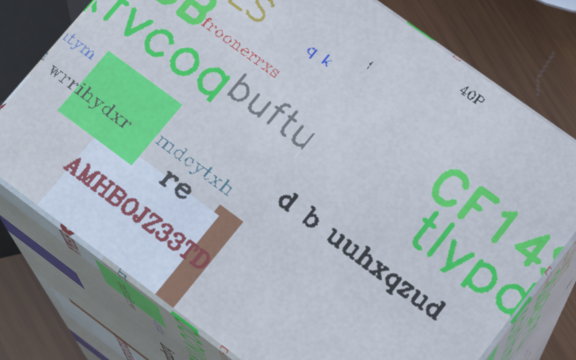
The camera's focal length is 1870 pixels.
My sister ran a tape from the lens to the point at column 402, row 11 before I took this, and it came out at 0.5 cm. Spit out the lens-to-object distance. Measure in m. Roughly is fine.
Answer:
Roughly 0.5 meters. The 0.5 cm figure must have the wrong number or unit.
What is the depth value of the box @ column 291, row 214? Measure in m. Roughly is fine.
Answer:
0.31 meters, roughly.
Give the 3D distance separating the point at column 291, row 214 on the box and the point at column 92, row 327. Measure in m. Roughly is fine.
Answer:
That's roughly 0.1 meters.
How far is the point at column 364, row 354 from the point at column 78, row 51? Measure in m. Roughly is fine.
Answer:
Just about 0.07 meters.
